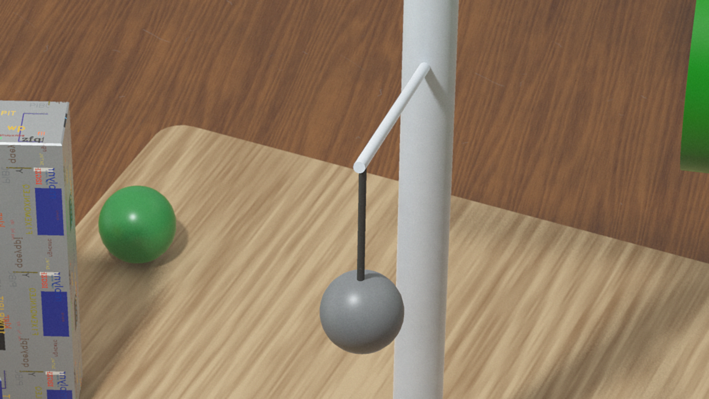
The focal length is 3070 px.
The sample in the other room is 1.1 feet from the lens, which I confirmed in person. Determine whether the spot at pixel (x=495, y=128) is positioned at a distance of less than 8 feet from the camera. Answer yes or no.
yes
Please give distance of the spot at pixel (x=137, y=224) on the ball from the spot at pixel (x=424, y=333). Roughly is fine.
1 foot
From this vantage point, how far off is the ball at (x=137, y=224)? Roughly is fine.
6 feet
